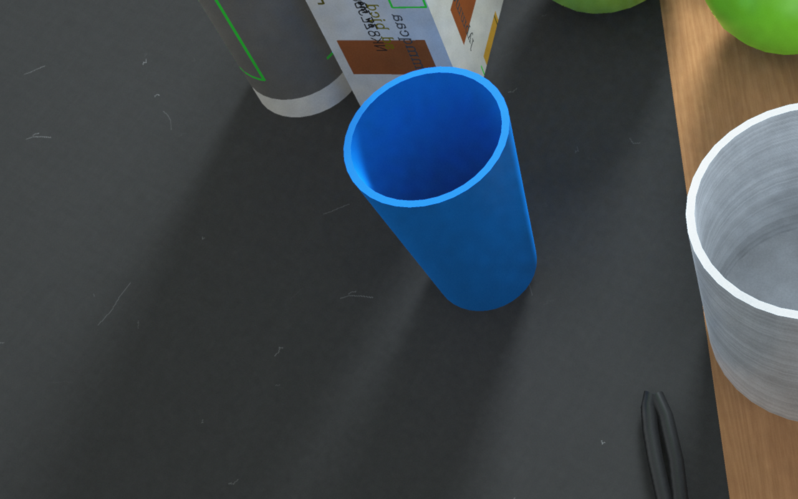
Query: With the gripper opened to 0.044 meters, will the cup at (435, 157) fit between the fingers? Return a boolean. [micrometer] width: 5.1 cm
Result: false
